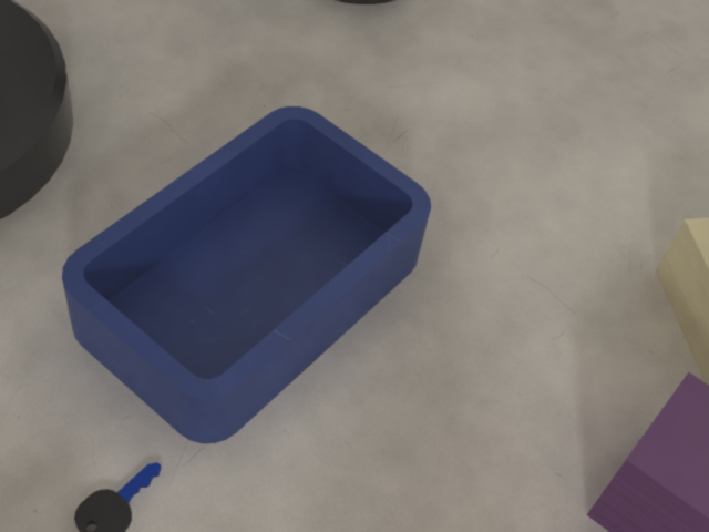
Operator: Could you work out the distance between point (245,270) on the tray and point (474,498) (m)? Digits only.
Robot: 0.134
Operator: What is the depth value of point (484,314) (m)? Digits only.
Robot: 0.438
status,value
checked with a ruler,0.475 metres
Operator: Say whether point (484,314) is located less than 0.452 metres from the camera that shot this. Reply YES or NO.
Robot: NO
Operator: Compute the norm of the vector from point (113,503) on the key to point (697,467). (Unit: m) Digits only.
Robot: 0.223
